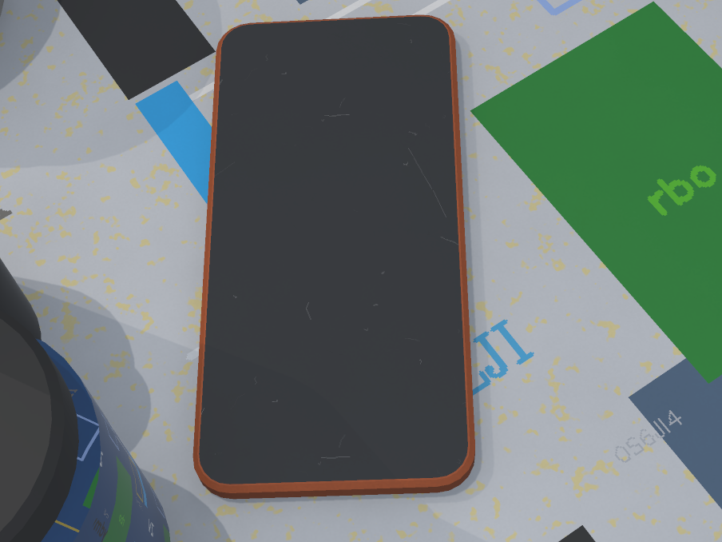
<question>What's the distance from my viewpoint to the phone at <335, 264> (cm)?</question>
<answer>37.9cm or so.</answer>
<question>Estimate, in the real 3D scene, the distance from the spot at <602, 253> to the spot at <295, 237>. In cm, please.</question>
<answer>approx 9.1cm</answer>
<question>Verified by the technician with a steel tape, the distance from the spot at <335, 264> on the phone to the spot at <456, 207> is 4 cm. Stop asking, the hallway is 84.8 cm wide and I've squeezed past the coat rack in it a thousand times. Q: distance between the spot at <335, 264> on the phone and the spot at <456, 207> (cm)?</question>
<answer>I get 4cm.</answer>
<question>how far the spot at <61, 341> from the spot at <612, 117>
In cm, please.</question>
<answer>18.2cm</answer>
